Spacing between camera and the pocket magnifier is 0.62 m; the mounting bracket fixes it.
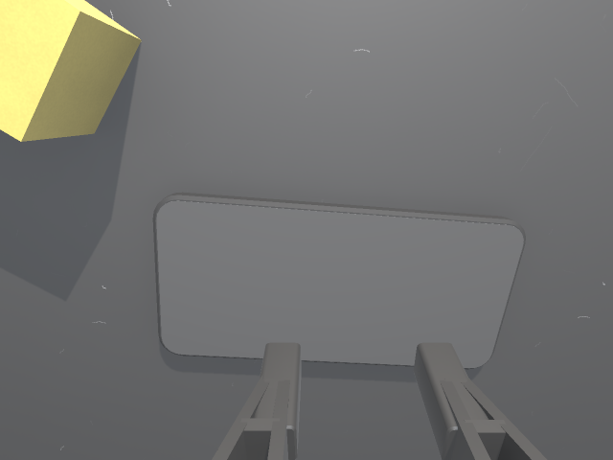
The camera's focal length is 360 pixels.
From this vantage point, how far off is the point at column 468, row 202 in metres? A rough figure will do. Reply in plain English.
The distance between the lens and the point at column 468, row 202 is 0.15 m.
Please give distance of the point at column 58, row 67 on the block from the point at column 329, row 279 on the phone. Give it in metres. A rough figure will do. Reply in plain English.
The straight-line distance between the point at column 58, row 67 on the block and the point at column 329, row 279 on the phone is 0.11 m.
